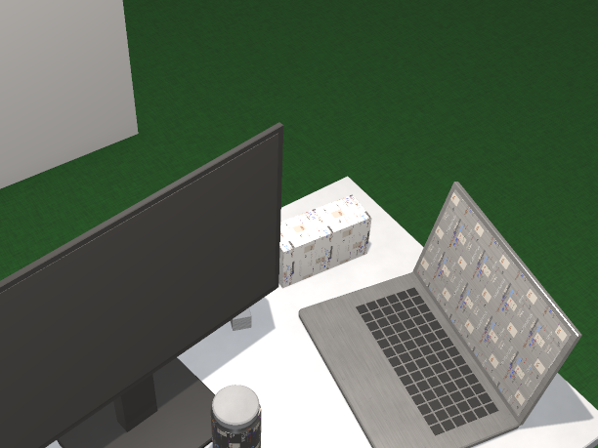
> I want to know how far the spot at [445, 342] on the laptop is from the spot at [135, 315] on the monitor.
54 cm.
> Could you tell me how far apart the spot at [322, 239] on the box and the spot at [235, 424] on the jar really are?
40.5 cm.
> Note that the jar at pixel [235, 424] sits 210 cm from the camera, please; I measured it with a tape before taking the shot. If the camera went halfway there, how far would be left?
105 cm.
